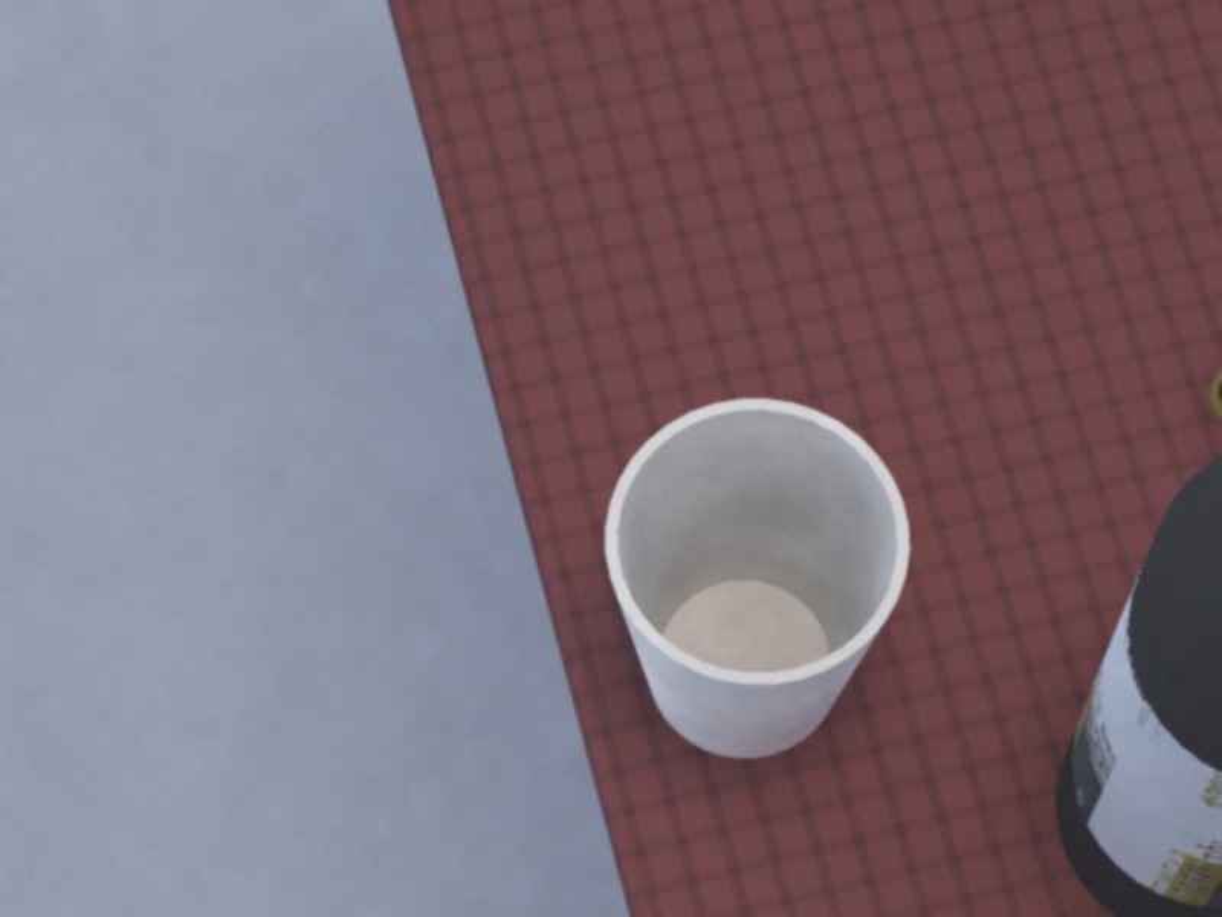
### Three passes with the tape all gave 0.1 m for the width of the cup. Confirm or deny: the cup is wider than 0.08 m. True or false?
true

